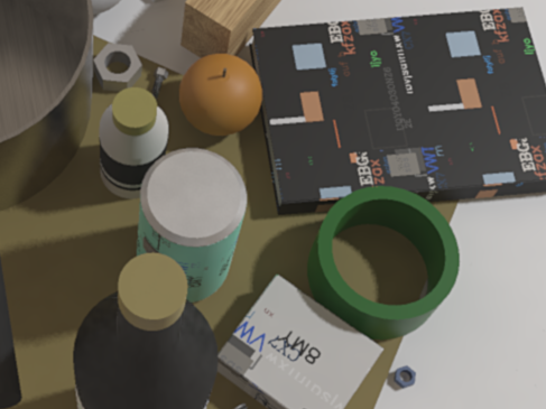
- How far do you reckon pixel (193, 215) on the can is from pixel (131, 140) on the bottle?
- approx. 87 mm
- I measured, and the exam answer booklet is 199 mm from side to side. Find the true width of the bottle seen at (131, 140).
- approx. 45 mm
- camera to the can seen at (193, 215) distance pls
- approx. 701 mm
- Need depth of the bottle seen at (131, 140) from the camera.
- approx. 766 mm
